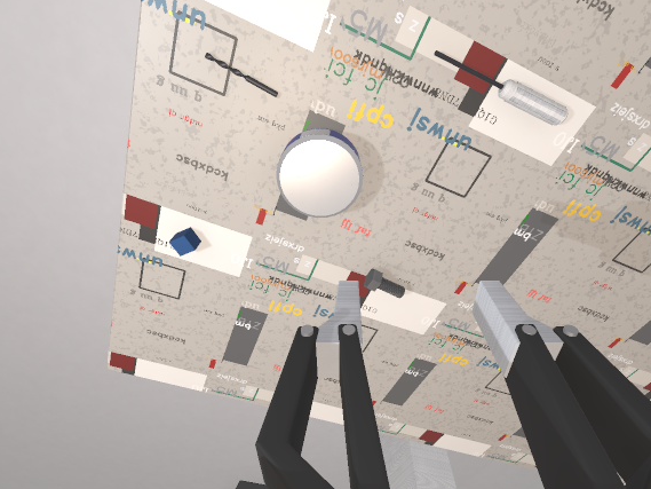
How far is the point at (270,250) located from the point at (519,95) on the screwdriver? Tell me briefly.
Close to 0.304 m.
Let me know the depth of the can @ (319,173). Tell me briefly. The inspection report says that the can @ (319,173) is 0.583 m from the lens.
Using the given value, 0.583 m.
